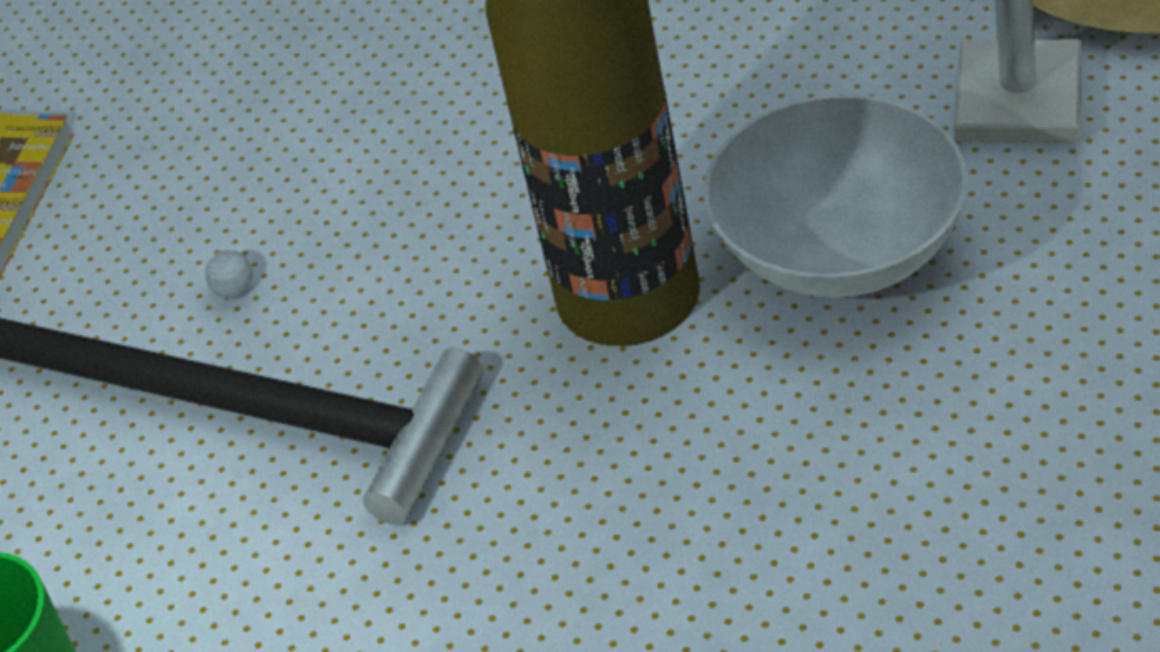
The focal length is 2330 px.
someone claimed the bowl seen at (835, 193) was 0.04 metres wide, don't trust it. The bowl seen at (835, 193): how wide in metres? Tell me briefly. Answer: About 0.15 metres across.
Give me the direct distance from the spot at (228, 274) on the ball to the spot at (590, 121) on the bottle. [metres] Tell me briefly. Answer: My estimate is 0.3 metres.
